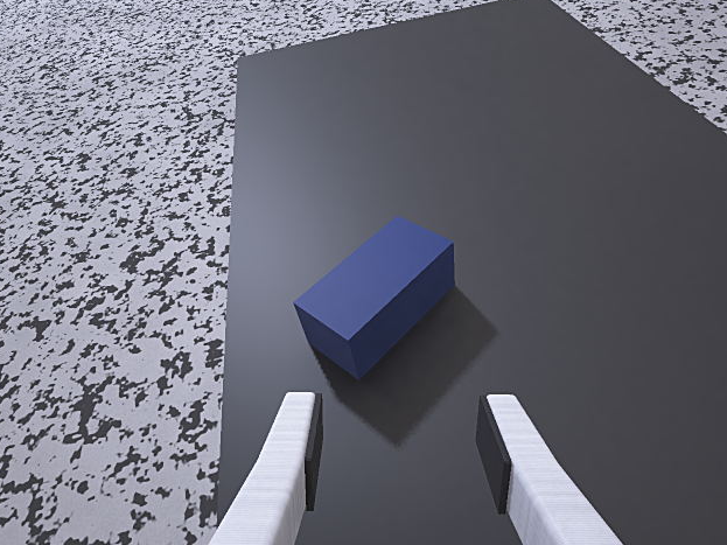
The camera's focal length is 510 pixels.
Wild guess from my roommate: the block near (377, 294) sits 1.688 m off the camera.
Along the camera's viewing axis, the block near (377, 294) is 0.159 m out.
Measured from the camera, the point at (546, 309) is 0.172 m away.
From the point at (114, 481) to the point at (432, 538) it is 0.095 m.
